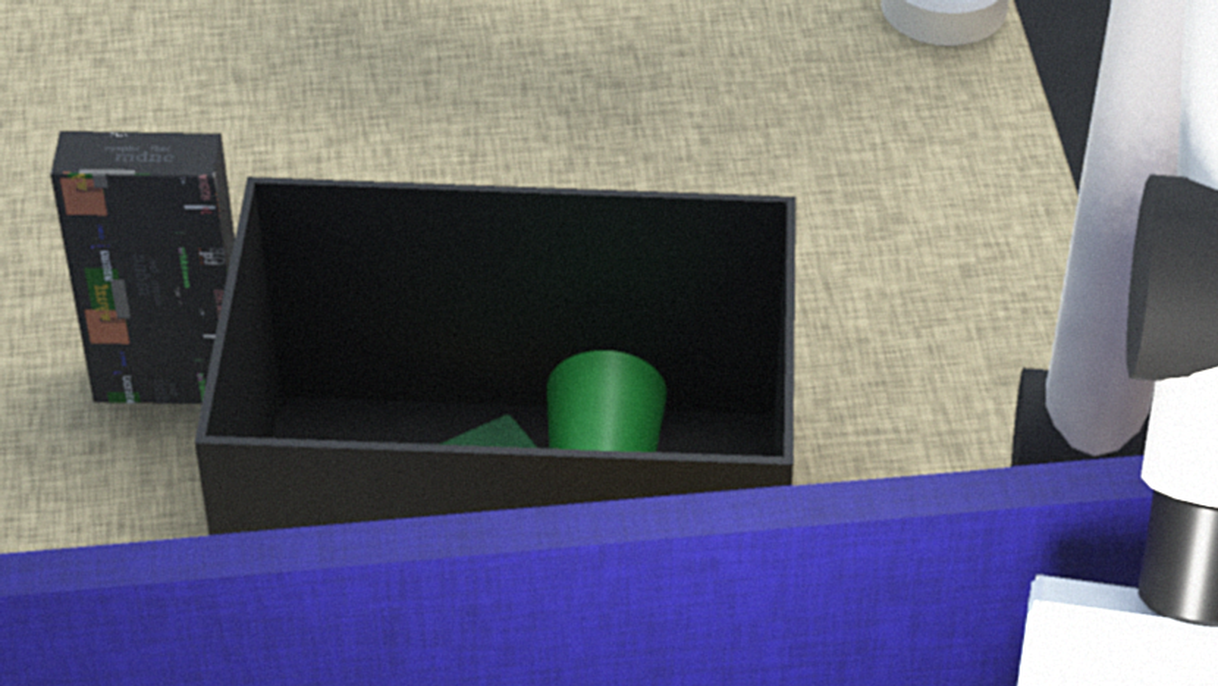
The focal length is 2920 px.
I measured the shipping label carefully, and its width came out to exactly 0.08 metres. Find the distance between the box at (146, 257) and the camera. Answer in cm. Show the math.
Real span ≈ 8.9 cm
Edges: (68, 267), (228, 267)
Apparent span = 228 - 68 = 160 px
Depth = focal length · real span / apparent span = 2920 · 8.9 / 160 = 162.4 cm
